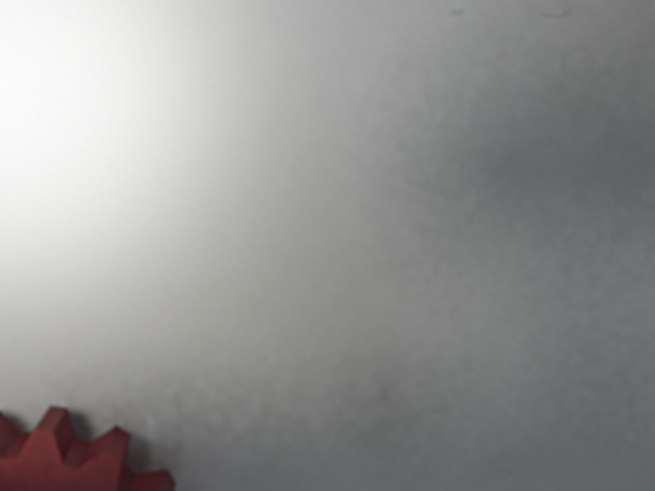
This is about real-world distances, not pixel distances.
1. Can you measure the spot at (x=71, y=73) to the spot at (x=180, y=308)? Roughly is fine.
Roughly 0.04 m
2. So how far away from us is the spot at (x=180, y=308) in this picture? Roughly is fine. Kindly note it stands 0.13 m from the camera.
0.13 m
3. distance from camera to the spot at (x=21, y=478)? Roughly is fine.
Roughly 0.12 m
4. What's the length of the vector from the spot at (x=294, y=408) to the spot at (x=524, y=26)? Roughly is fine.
Roughly 0.07 m
